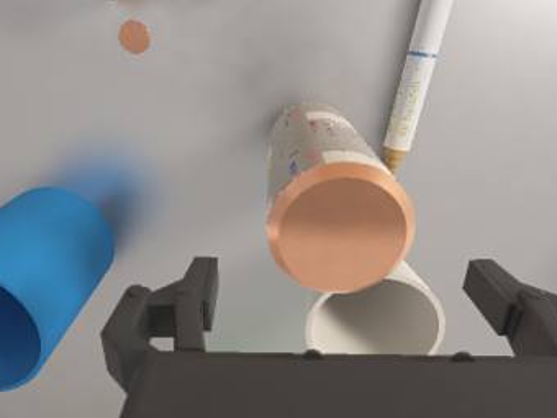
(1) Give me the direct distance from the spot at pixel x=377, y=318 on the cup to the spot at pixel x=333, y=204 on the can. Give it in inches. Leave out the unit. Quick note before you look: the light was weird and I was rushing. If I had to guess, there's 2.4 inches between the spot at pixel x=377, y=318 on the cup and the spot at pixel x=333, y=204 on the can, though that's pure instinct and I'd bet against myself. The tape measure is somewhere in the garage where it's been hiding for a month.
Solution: 6
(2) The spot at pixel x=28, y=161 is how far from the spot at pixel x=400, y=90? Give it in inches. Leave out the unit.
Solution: 9.7
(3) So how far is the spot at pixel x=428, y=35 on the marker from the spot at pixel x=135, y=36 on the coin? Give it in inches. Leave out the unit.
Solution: 6.6
